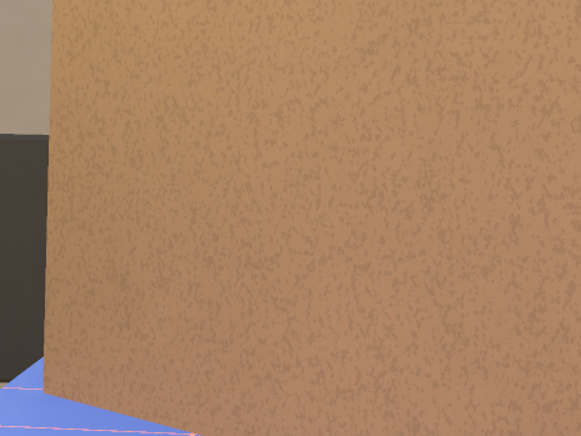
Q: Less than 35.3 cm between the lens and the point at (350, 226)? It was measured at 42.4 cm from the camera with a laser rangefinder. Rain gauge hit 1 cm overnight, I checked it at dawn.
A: No
